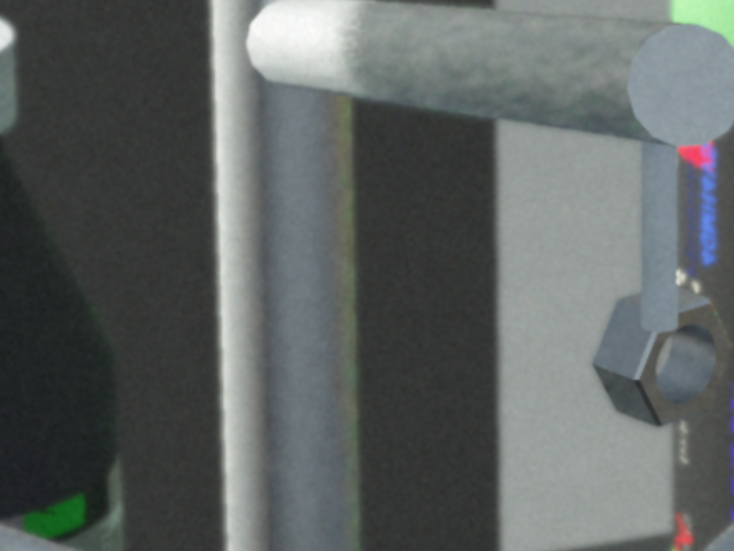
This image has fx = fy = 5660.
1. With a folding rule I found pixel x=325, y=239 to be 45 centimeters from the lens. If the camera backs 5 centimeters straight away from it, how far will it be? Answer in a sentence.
It works out to 50 centimeters.
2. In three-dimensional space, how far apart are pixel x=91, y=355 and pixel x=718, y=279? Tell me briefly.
14.6 centimeters
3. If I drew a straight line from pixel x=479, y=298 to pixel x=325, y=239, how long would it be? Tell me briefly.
140.6 centimeters
